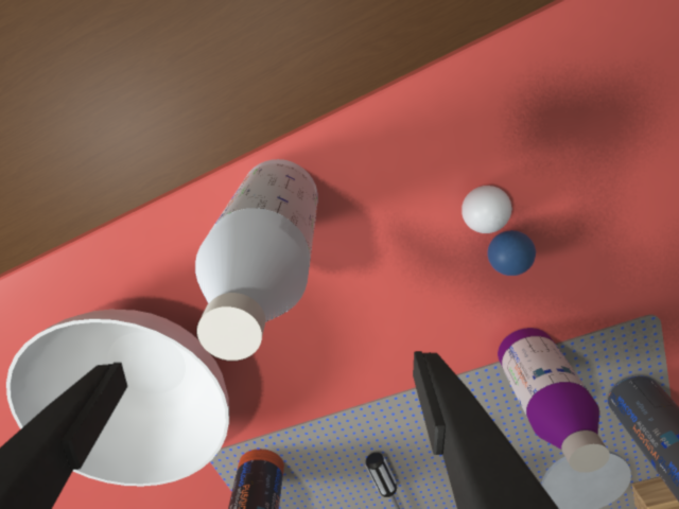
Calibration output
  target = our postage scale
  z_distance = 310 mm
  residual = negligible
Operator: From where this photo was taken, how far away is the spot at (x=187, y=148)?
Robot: 1207 mm
